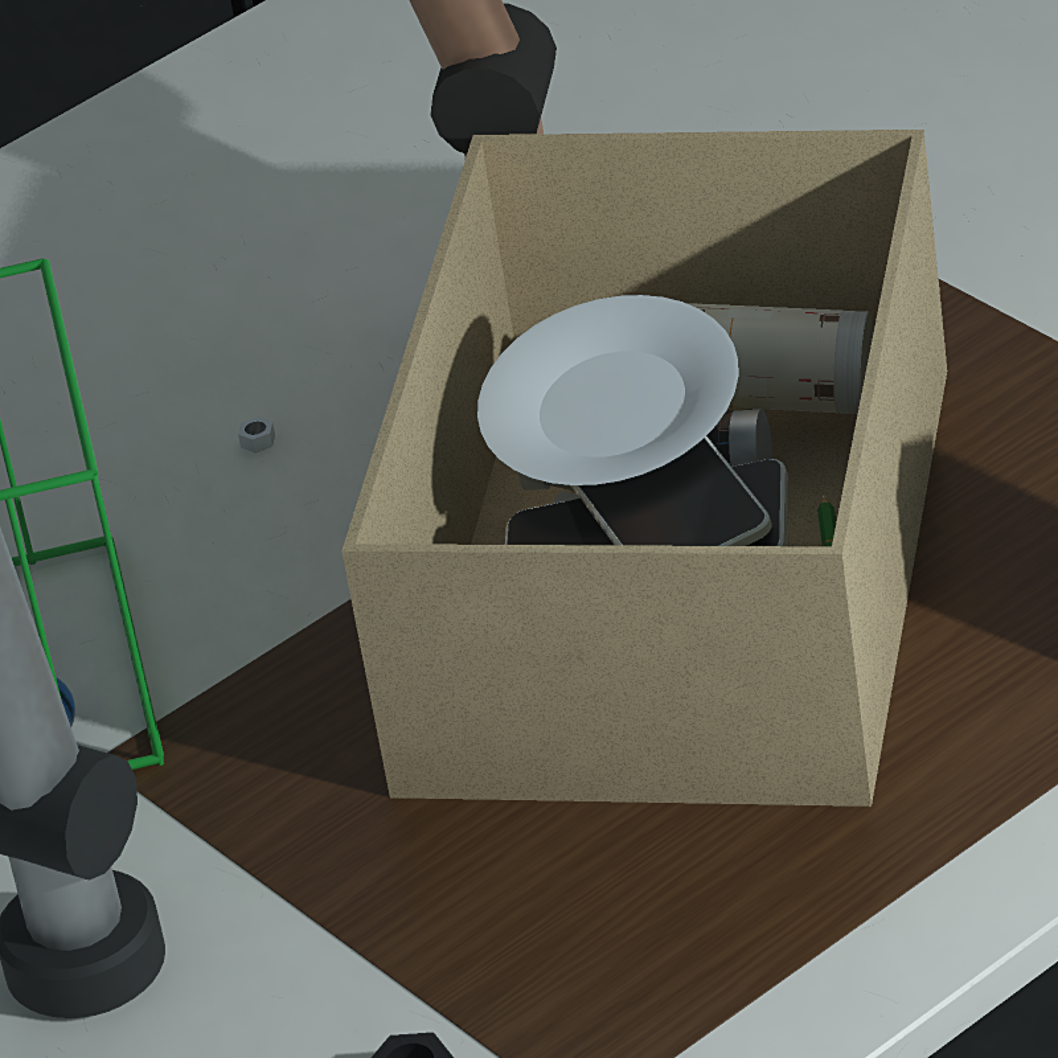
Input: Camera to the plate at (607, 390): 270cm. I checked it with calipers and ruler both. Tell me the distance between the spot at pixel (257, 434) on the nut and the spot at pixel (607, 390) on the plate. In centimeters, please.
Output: Approx. 29 cm.
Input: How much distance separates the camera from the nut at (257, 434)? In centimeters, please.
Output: Approx. 290 cm.
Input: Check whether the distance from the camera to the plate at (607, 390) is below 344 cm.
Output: Yes.
